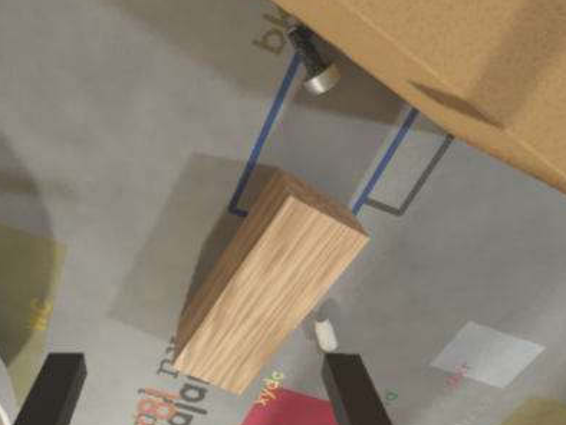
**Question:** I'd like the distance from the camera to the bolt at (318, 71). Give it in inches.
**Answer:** I'd estimate 7.2 in.

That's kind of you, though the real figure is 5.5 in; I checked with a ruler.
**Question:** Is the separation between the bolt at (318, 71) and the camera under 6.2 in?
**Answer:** yes

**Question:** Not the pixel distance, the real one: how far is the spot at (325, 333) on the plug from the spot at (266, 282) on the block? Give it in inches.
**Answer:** It comes to 2.3 in.

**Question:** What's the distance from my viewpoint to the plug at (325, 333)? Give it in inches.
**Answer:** The camera is 7.4 in from the plug at (325, 333).

